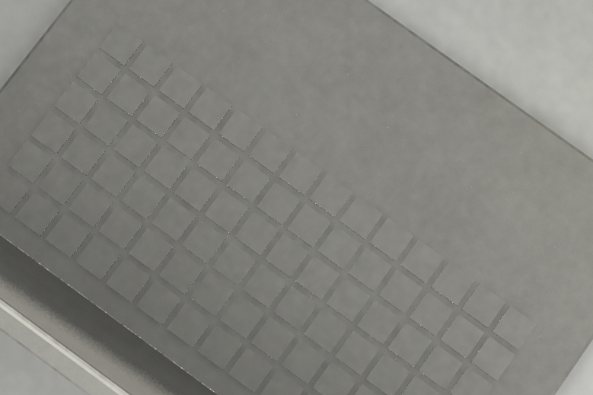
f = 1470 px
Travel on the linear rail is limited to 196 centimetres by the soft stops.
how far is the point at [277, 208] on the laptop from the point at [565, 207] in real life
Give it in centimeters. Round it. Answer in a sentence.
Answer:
That's roughly 15 centimetres.
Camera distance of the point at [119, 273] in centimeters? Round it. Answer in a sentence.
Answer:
The depth is 74 centimetres.
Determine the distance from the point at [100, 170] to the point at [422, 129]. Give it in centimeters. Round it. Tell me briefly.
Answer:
Approximately 17 centimetres.
